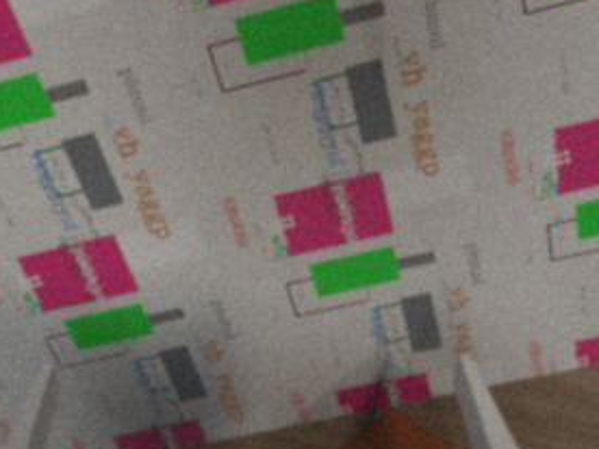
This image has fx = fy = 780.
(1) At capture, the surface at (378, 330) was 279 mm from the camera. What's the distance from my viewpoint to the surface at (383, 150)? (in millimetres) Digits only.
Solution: 239
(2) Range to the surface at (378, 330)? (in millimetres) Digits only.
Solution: 279
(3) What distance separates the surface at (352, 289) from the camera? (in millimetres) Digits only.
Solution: 268
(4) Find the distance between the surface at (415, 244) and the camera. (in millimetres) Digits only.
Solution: 259
